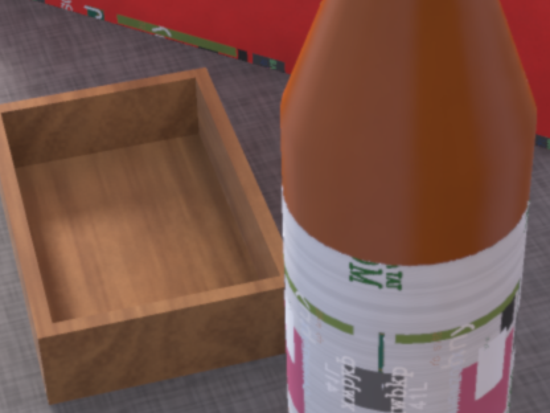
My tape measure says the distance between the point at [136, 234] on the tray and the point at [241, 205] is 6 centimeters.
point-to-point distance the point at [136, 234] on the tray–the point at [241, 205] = 6 centimeters
